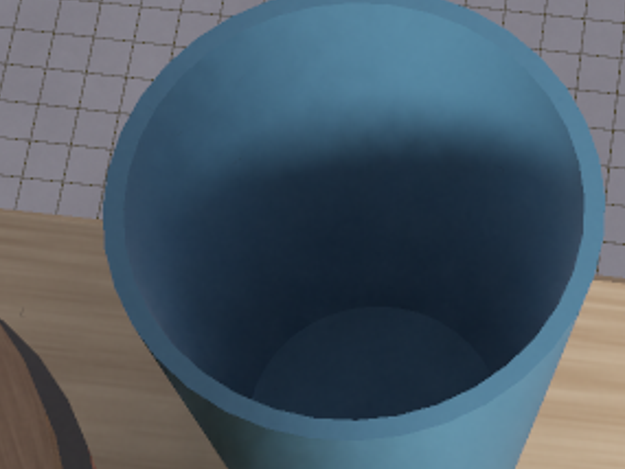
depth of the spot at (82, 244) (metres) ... 0.49
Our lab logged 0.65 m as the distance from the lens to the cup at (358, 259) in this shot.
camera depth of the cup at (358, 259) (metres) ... 0.65
